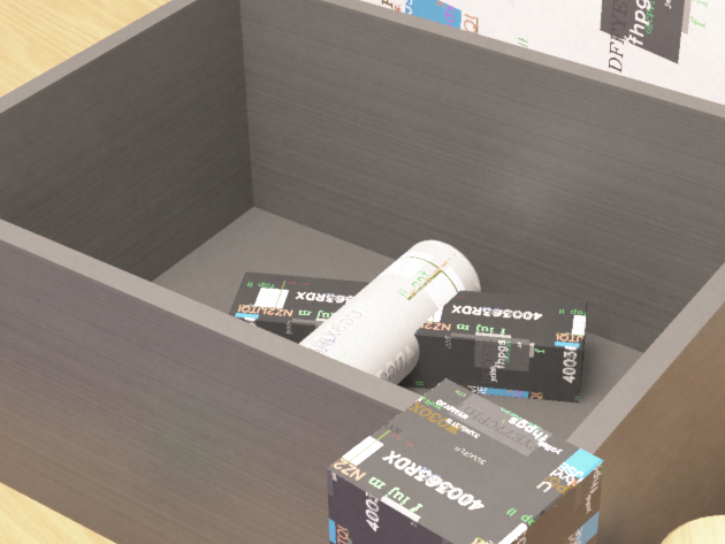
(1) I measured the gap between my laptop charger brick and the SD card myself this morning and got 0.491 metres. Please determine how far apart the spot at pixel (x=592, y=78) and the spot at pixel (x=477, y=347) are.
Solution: 0.16 metres.
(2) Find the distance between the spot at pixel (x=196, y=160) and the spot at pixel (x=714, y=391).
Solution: 0.402 metres.
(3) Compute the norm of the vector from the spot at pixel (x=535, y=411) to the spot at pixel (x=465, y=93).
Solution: 0.185 metres.
